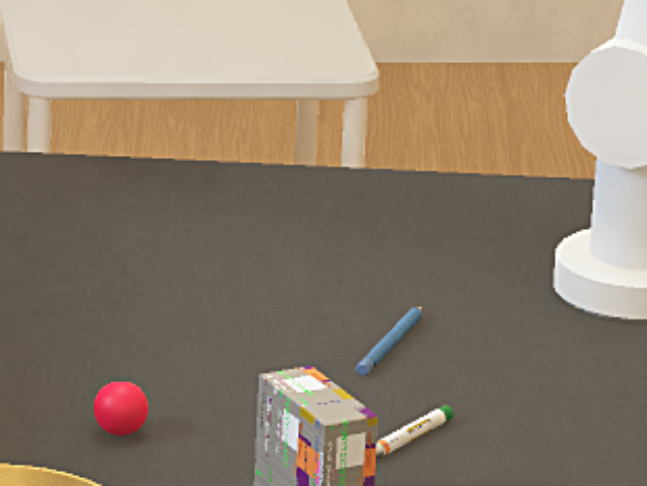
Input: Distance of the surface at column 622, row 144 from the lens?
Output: Estimated at 10.5 ft.
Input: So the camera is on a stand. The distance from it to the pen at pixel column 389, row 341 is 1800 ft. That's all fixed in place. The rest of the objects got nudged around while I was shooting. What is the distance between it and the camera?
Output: I think there's been a mix-up: it looks like 10.4 ft, not 1800 ft.
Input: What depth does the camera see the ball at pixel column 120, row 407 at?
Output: It's roughly 9.7 ft from the lens.
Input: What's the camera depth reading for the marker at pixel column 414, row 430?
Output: Its depth is about 9.8 ft.
